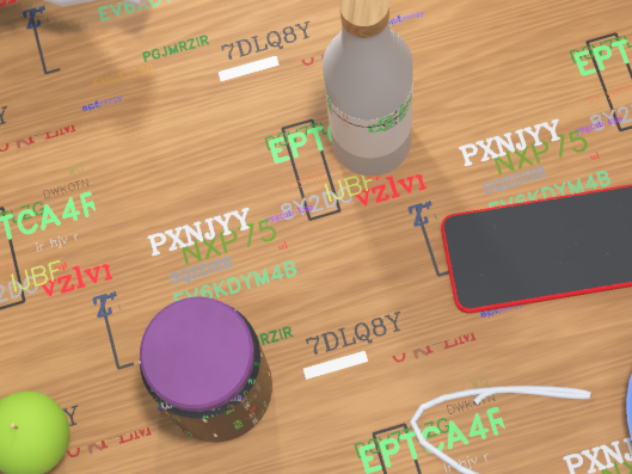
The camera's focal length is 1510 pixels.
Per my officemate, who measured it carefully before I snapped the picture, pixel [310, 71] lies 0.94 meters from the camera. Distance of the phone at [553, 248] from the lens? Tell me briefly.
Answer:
That's 0.891 meters.
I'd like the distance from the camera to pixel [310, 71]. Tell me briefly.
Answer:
The answer is 0.94 meters.
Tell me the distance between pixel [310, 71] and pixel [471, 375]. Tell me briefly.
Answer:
0.216 meters
